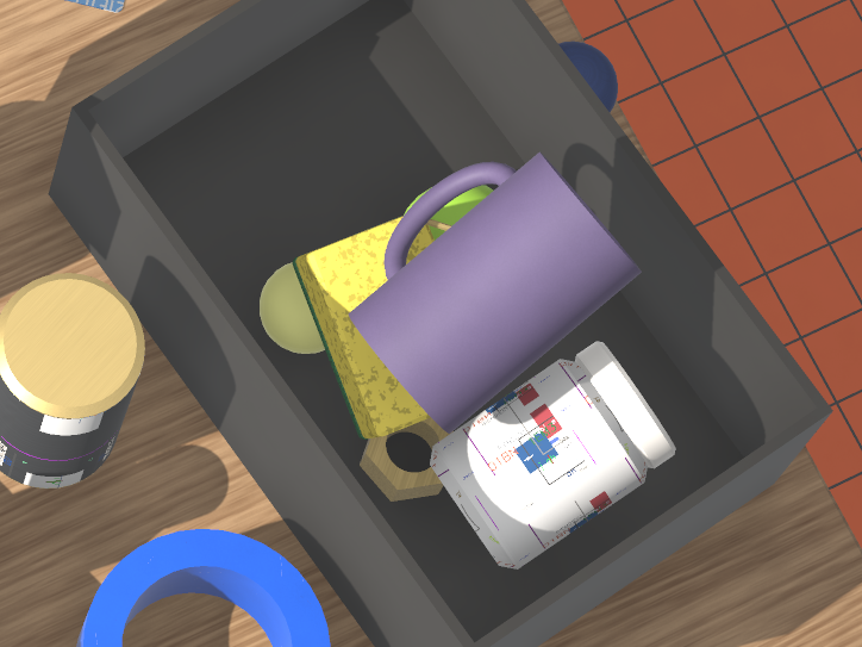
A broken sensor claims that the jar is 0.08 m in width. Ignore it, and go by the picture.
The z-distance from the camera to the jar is 2.32 m.
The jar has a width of 0.07 m.
